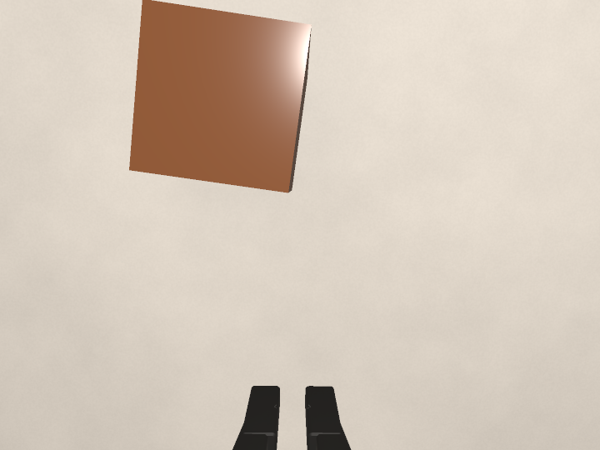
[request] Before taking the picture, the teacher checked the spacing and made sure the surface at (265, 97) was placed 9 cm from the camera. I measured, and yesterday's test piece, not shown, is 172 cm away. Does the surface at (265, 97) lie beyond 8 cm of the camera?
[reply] Yes.
